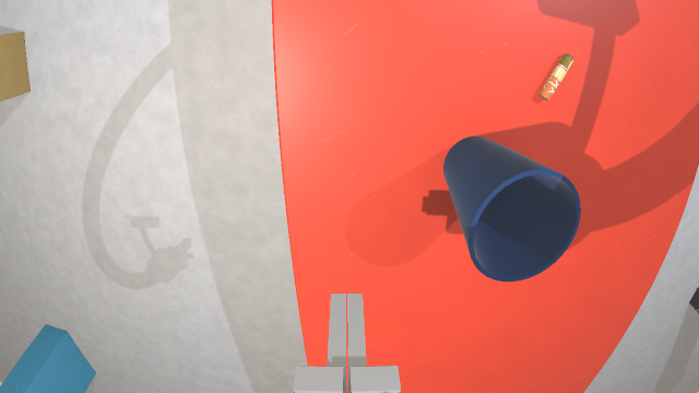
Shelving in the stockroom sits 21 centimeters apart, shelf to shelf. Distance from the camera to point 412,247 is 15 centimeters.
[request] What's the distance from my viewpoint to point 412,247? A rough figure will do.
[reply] 15 centimeters
